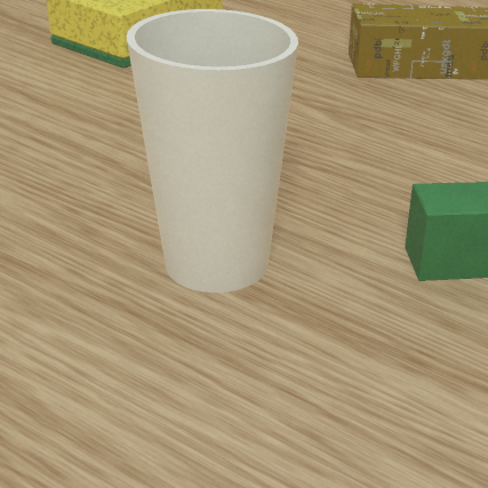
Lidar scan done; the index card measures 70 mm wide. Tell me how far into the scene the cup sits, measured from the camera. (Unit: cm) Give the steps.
Real size ≈ 5.5 cm
Endpoints: (148, 160), (284, 137)
Apparent size = √((284 − 148)² + (160 − 137)²) = 138 px
Focal length ≈ 900 px
Distance = focal length × real size / apparent size = 900 × 5.5 / 138 = 35.9 cm
